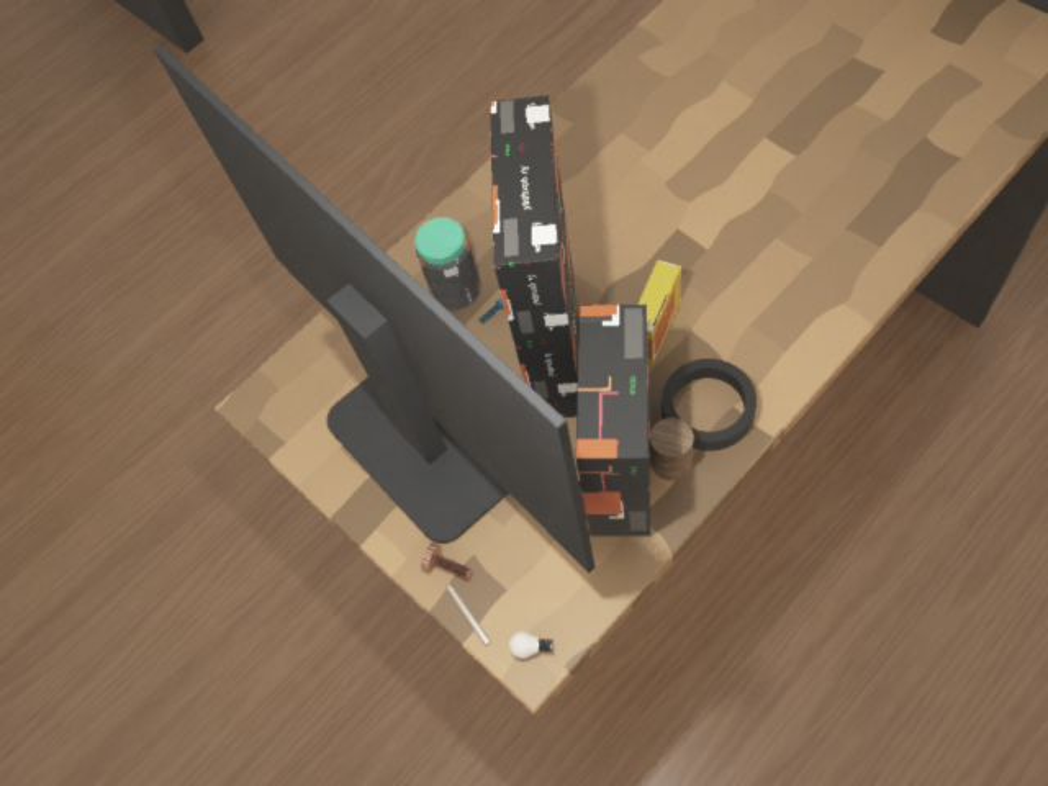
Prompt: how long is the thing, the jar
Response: 4.3 inches.

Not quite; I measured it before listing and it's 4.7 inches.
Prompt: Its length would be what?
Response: 4.7 inches.

